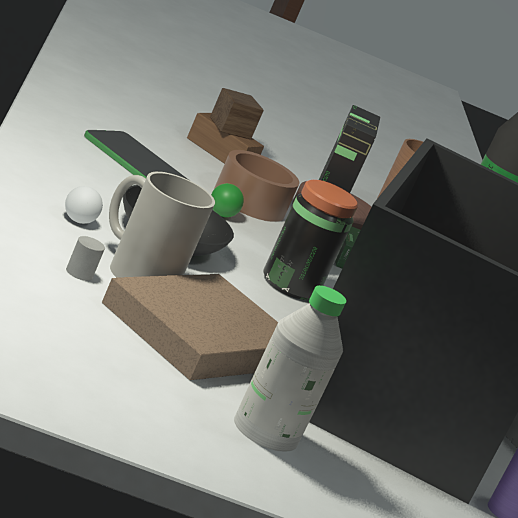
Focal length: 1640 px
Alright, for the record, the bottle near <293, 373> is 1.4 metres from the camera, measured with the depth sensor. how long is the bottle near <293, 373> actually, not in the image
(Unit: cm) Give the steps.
Distance ≈ 140.0 cm (from the question)
Edges: (259, 444), (333, 289)
Apparent size = √((333 - 259)² + (444 - 289)²) = 172 px
Actual size = distance × apparent size / focal length = 140.0 × 172 / 1640 = 14.7 cm
